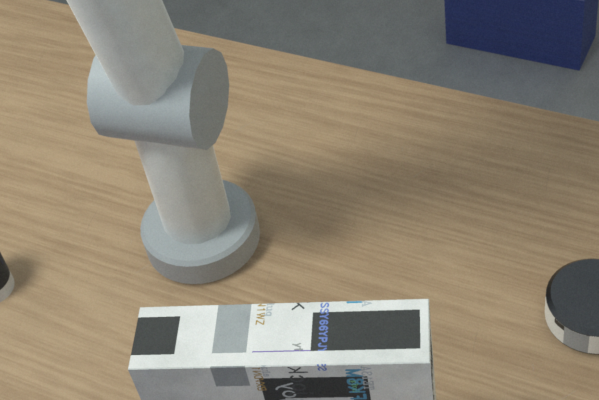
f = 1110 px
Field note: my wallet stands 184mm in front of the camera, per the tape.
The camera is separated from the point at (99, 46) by 870mm.
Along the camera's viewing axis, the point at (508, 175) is 1120mm out.
